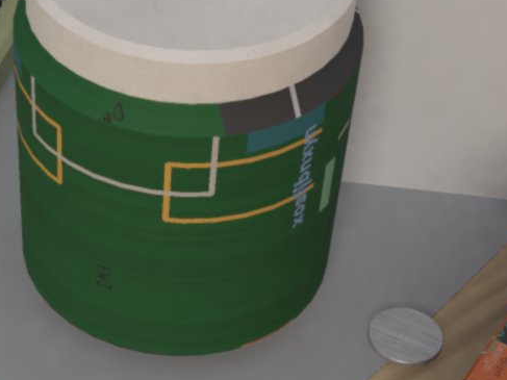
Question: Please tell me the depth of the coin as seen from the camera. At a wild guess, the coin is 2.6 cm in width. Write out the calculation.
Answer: Actual span ≈ 1.9 cm
Edge pixels: (369, 328), (442, 346)
Span in pixels = √((442 - 369)² + (346 - 328)²) = 75 px
Focal length ≈ 1420 px
Depth = focal length × actual span / span in pixels = 1420 × 1.9 / 75 = 36.0 cm
